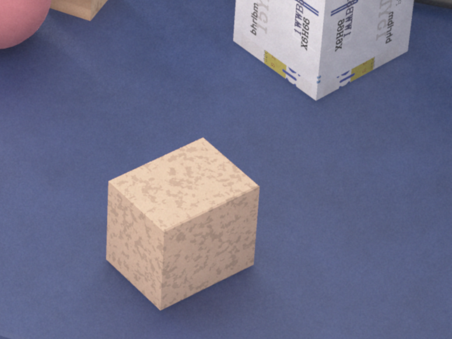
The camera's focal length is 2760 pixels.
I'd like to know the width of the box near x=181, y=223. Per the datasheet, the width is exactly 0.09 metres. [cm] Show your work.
Physical size ~ 9.0 cm (as stated)
There's nothing to calculate: the width is 9.0 cm.
